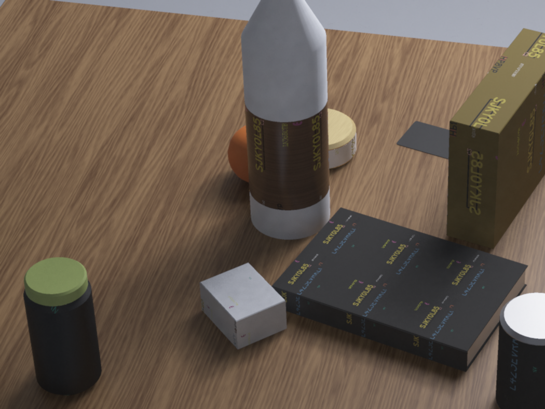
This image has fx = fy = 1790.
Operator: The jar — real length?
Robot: About 0.14 m
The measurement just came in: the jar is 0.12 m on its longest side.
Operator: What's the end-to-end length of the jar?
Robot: 0.12 m
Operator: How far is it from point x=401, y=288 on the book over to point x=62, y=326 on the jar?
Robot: About 0.31 m
